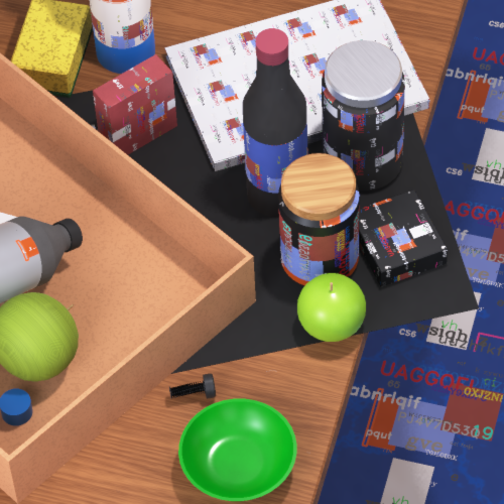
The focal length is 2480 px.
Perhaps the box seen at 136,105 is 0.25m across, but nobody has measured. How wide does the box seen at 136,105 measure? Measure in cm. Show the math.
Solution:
Distance ≈ 241.1 cm
Edge pixels: (98, 129), (172, 86)
Size in the image = √((172 - 98)² + (129 - 86)²) = 86 px
Real size = distance · size in the image / focal length = 241.1 · 86 / 2480 = 8.4 cm
